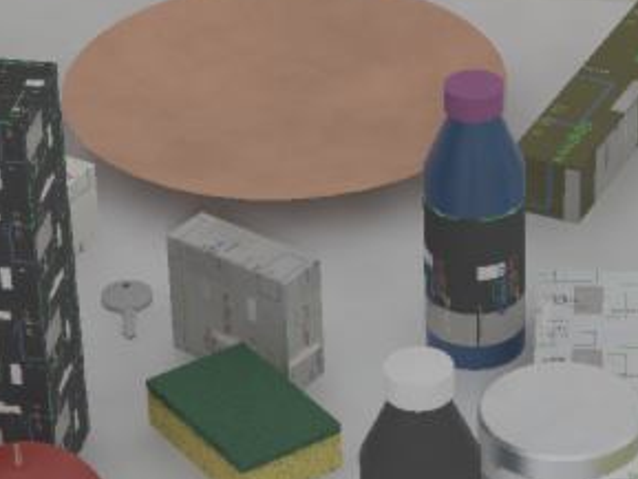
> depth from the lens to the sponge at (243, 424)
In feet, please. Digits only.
5
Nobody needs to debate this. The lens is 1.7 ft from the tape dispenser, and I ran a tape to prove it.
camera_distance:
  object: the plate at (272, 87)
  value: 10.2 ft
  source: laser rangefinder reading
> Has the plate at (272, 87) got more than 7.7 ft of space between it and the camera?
yep
